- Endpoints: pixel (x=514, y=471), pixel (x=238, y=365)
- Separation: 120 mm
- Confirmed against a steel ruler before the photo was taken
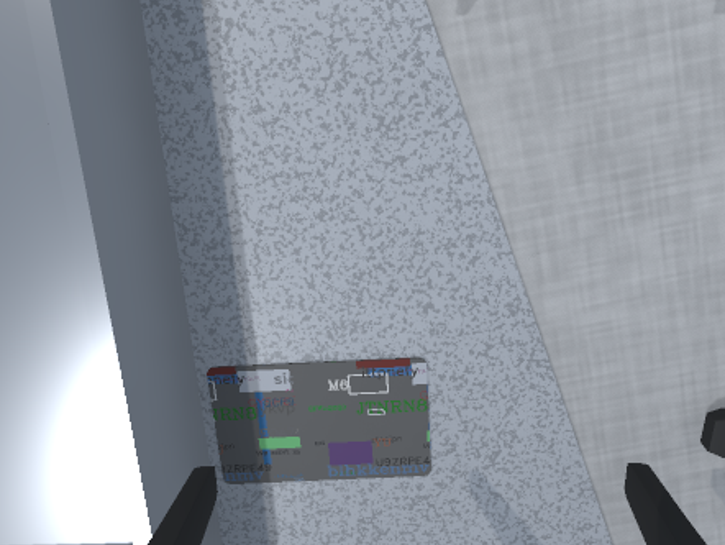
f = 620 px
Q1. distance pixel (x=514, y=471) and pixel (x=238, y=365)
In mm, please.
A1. It's 120 mm, as stated.

